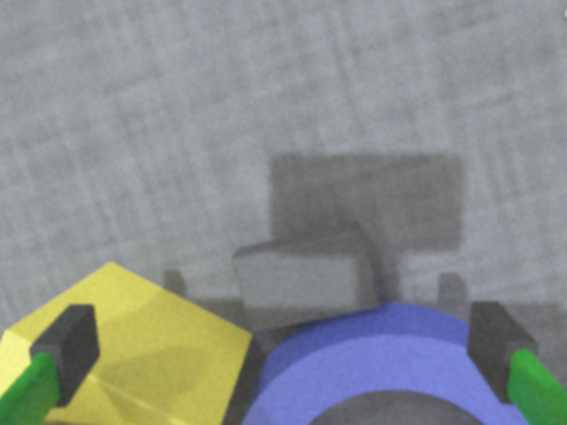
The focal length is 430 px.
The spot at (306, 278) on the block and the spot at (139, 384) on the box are 5.9cm apart.
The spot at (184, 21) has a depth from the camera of 14.6cm.
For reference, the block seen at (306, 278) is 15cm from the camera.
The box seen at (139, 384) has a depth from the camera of 12.2cm.
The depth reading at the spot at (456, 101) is 14.6cm.
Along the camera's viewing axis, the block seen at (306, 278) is 15cm out.
